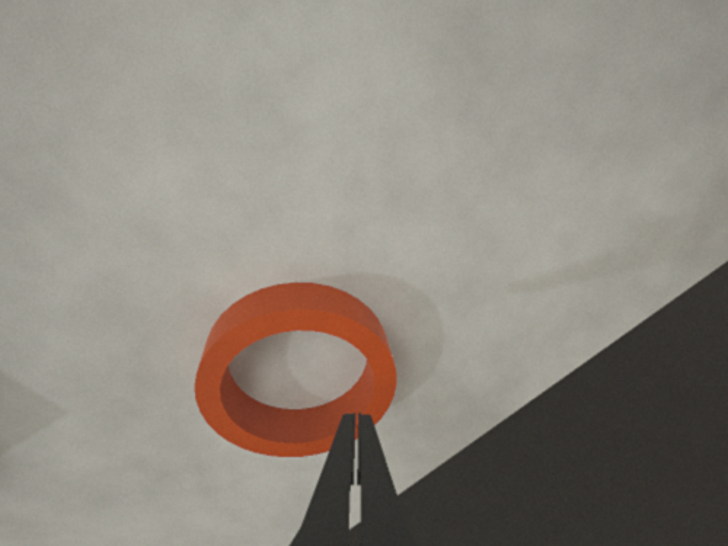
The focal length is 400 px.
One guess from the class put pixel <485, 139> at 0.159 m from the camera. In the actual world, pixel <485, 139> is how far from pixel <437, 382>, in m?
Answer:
0.143
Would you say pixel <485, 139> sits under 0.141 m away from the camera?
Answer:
nope
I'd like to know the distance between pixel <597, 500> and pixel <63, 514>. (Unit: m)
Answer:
2.473
